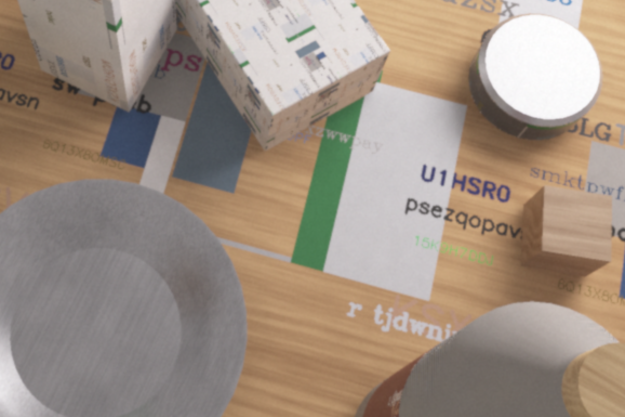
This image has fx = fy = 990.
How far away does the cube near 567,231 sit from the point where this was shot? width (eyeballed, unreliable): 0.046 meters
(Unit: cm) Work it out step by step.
True size ~ 5.6 cm
Edge pixels: (522, 224), (611, 238)
Size in the image = sqrt((611 - 522)**2 + (238 - 224)**2) = 90 px
Depth = focal length * true size / size in the image = 990 * 5.6 / 90 = 61.6 cm
